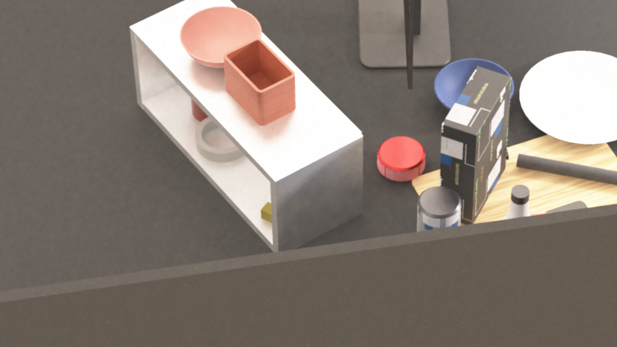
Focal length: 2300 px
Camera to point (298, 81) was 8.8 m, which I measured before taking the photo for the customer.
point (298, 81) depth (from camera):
8.8 m
